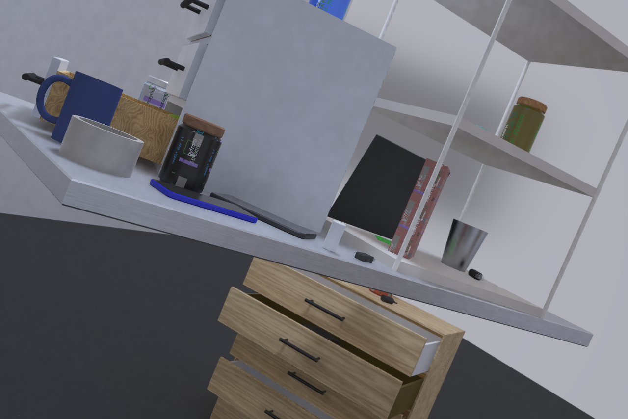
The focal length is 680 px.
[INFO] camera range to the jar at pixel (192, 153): 92.5 cm
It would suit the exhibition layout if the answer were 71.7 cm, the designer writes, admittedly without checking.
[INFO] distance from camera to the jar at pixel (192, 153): 92.5 cm
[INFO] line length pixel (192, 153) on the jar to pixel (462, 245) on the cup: 61.7 cm
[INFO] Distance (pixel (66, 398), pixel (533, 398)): 371.7 cm
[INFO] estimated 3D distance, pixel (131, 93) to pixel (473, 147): 364.6 cm
